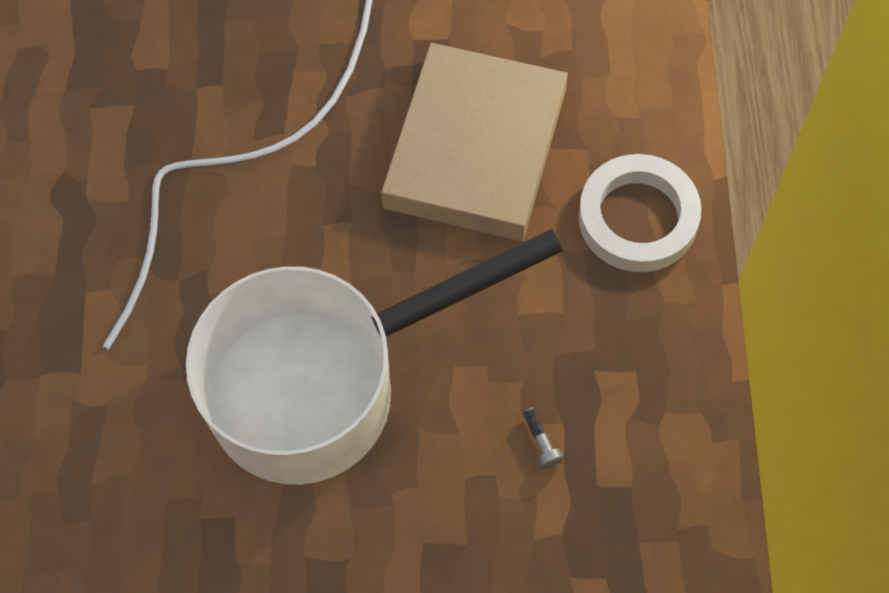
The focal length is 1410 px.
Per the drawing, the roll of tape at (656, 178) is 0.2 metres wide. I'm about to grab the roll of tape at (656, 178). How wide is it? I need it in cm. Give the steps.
Physical size ~ 20.0 cm (from the question)
Answer: 20.0 cm
